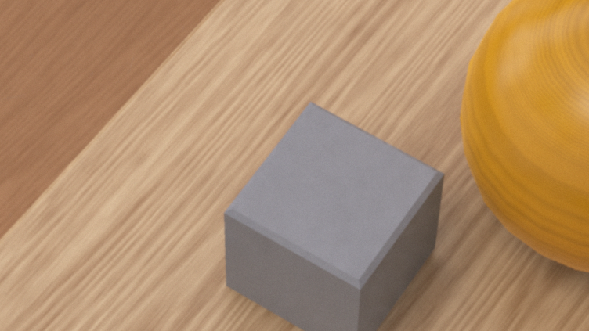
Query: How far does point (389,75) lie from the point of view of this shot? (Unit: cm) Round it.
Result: 61 centimetres
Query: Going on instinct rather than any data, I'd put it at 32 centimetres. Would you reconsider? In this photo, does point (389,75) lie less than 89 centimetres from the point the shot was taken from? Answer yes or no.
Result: yes
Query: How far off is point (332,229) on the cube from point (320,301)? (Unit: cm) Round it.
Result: 2 centimetres
